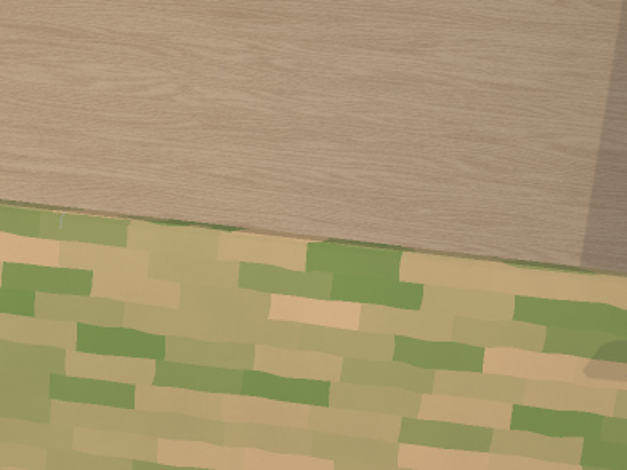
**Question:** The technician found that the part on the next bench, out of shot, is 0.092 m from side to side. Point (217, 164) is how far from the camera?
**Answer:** Approx. 1.076 m

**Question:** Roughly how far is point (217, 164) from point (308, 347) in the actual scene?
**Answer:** Approx. 0.922 m

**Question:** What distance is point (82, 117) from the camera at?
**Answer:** Approx. 1.098 m

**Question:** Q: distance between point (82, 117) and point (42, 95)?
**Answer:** Approx. 0.078 m

